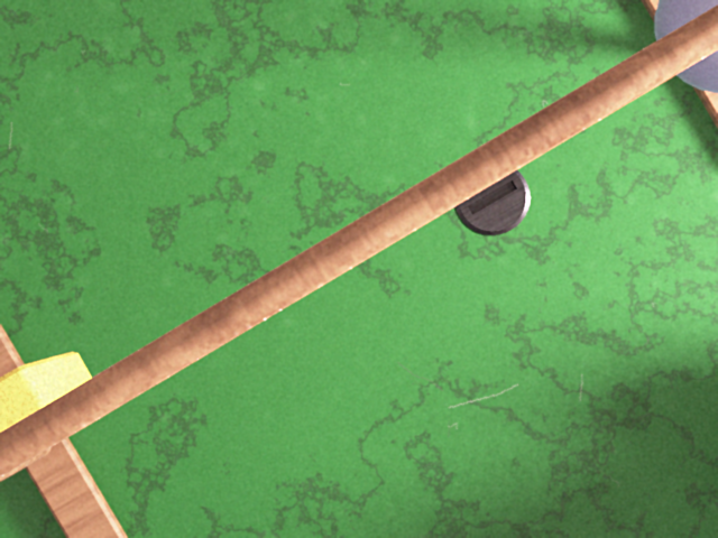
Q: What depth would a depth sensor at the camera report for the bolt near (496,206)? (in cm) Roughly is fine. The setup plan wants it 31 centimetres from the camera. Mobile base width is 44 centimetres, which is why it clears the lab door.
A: roughly 55 centimetres
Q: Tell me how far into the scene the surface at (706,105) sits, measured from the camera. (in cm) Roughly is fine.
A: roughly 85 centimetres
